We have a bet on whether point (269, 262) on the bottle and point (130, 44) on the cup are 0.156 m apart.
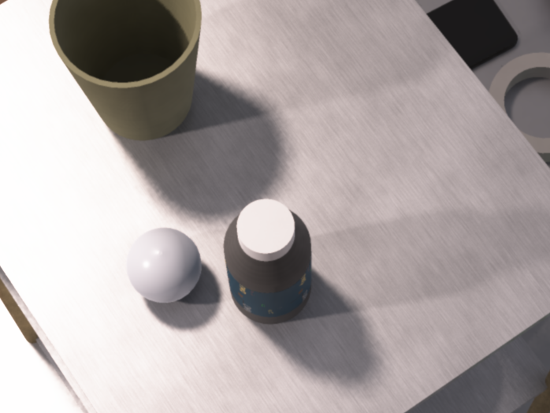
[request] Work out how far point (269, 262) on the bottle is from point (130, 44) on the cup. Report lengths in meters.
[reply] 0.197
